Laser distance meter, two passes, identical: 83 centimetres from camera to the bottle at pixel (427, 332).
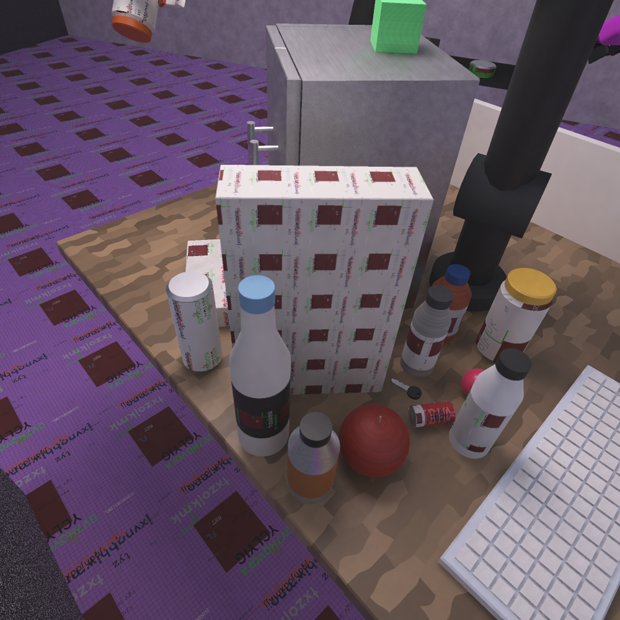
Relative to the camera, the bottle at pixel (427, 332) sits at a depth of 83 centimetres.
